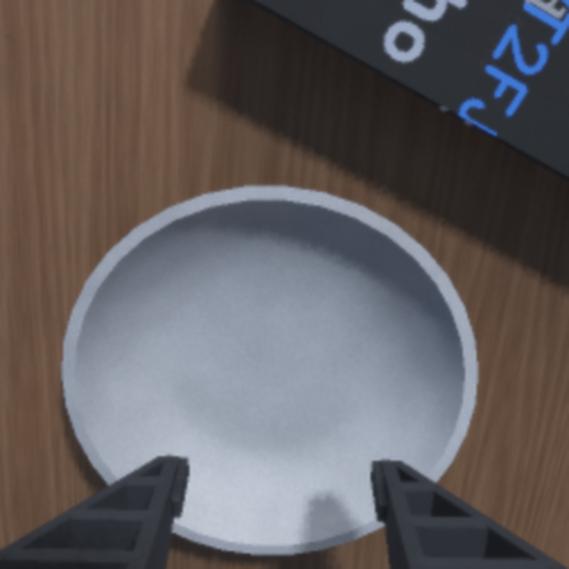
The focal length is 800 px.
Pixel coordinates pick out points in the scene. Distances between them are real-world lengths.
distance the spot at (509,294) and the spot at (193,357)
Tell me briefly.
It's about 8.2 centimetres.
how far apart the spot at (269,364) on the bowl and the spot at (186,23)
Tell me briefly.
Roughly 8.4 centimetres in a straight line.
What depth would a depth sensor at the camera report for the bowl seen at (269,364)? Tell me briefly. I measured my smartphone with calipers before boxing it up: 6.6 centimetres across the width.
About 20.6 centimetres.
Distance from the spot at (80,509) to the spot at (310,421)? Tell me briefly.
I'd say 7.9 centimetres.
